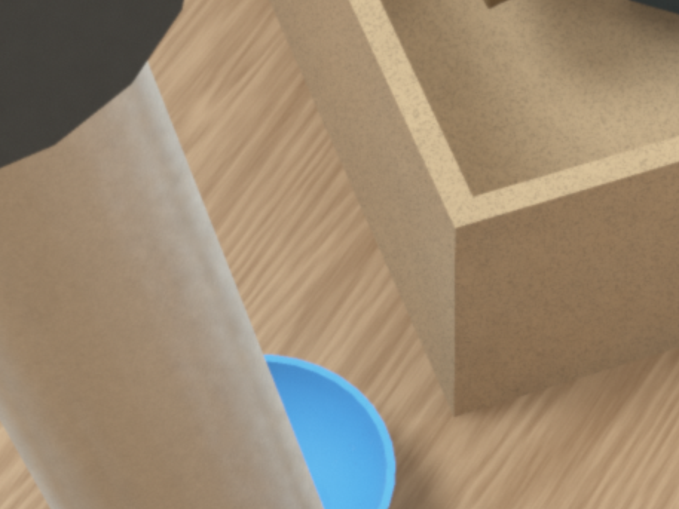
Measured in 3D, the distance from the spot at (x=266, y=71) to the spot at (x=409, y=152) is 17.5 centimeters.
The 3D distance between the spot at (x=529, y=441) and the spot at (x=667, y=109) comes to 16.8 centimeters.
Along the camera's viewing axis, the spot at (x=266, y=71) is 122.1 centimeters out.
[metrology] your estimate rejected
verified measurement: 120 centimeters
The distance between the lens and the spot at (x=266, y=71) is 120 centimeters.
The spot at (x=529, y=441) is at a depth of 109.2 centimeters.
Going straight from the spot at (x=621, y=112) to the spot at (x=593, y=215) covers 16 centimeters.
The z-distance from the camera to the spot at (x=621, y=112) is 117.9 centimeters.
